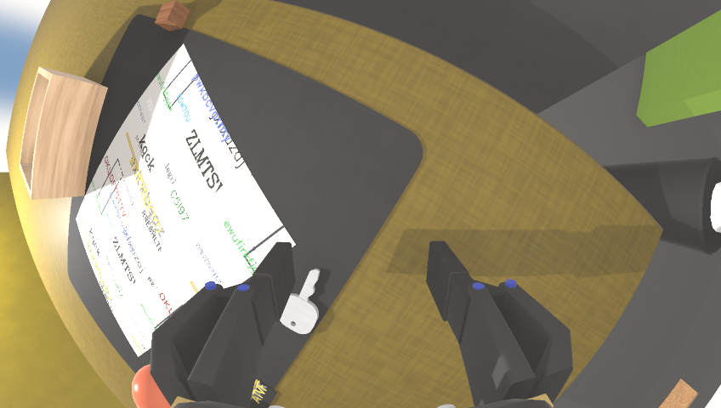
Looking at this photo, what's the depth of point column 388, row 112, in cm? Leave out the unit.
16.2
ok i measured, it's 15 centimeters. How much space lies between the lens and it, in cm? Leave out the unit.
15
